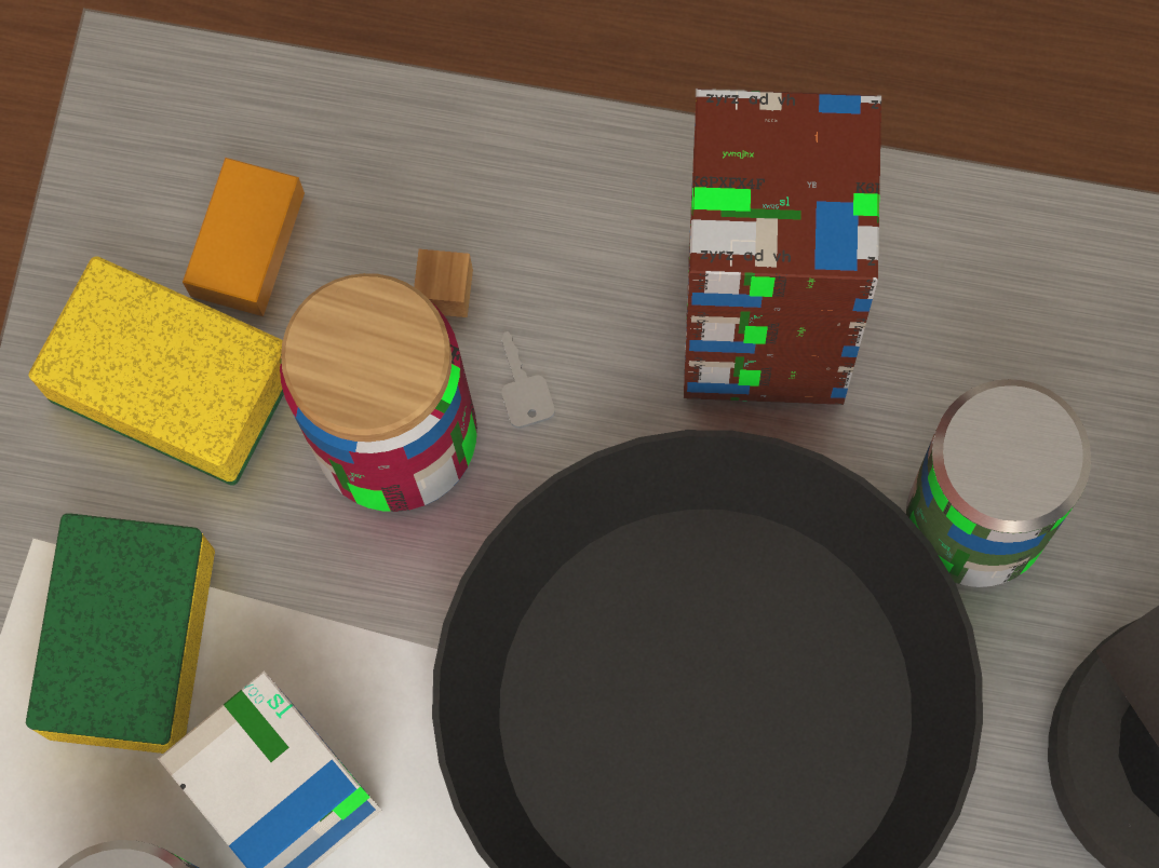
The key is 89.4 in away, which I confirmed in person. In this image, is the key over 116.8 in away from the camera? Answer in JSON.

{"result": false}

